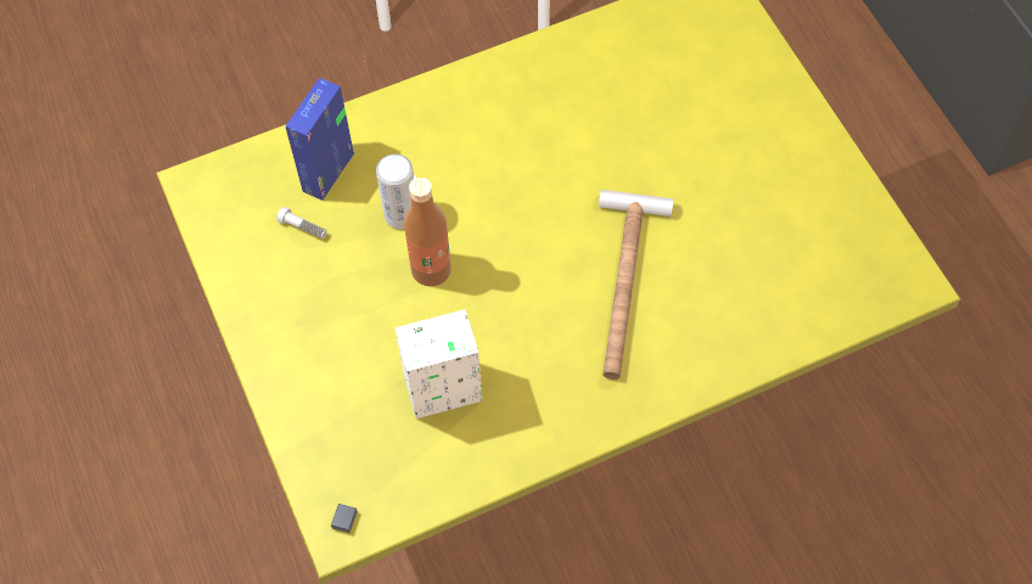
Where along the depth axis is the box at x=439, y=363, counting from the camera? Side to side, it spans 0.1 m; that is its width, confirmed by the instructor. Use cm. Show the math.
True size = 10.0 cm (your figure)
Edges: (404, 373), (477, 354)
Size in the image = √((477 − 404)² + (373 − 354)²) = 75 px
Focal length ≈ 1460 px
Depth = focal length × true size ÷ size in the image = 1460 × 10.0 ÷ 75 = 194.7 cm
